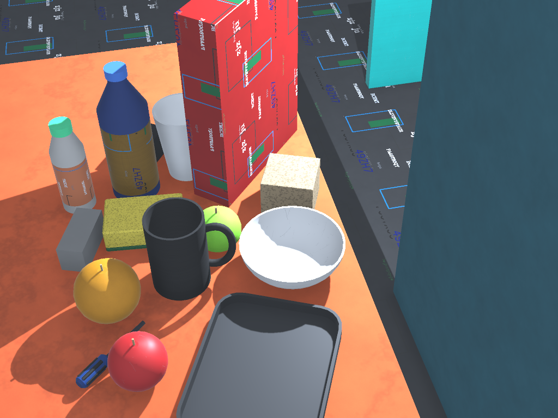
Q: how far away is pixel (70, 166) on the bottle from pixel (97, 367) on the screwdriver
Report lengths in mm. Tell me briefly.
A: About 297 millimeters apart.
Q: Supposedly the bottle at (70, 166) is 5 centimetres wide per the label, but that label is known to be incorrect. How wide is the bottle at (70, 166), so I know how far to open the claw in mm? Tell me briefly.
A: Somewhere near 47 millimeters.
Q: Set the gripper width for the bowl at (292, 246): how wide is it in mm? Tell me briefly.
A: Somewhere near 138 millimeters.
